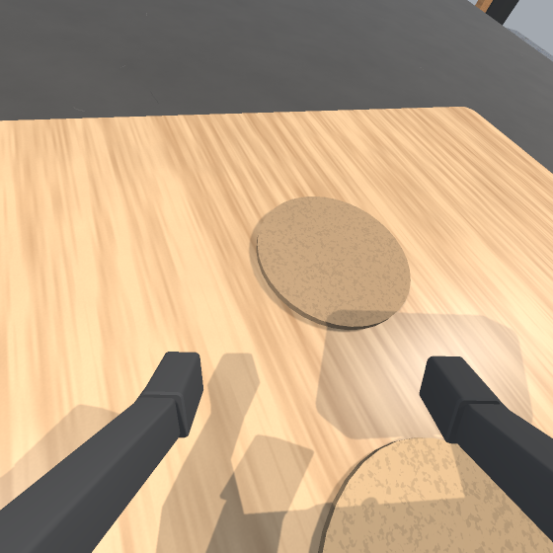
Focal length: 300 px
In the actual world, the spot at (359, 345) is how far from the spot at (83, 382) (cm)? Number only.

11.3

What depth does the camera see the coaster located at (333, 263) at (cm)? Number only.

15.7

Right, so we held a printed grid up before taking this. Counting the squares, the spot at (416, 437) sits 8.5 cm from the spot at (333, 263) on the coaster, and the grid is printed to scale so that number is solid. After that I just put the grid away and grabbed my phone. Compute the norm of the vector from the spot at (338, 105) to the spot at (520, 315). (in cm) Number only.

21.9

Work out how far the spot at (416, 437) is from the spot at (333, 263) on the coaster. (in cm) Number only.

8.5

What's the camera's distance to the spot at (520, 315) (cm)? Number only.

17.1

